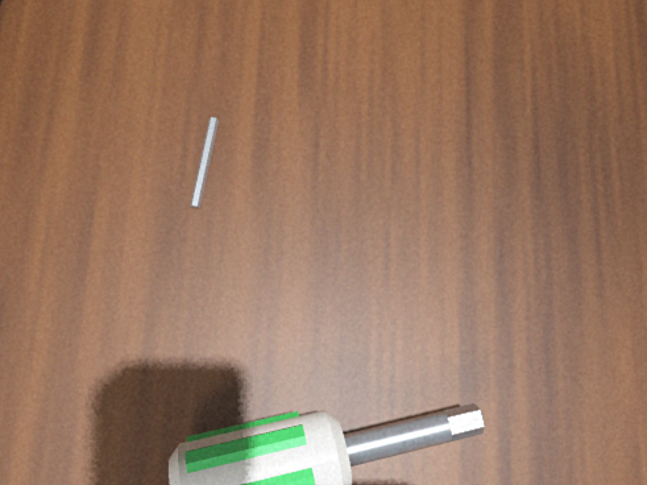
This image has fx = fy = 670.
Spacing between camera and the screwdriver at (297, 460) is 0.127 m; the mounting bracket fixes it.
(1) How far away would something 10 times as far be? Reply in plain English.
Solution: Going by the figure you gave, it's 1.27 m.
